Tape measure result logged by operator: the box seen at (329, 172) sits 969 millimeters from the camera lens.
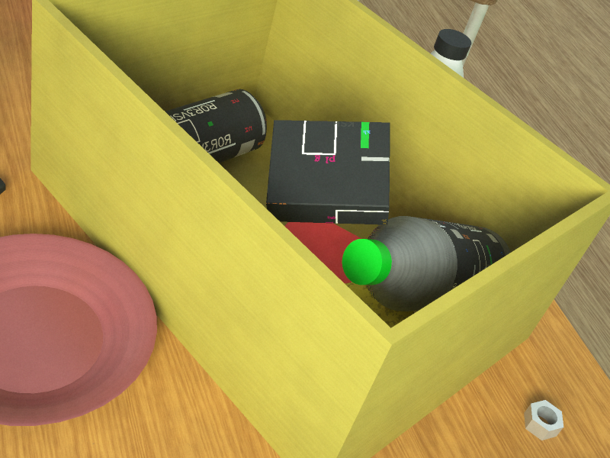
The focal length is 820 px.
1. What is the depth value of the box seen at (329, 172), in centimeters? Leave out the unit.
96.9
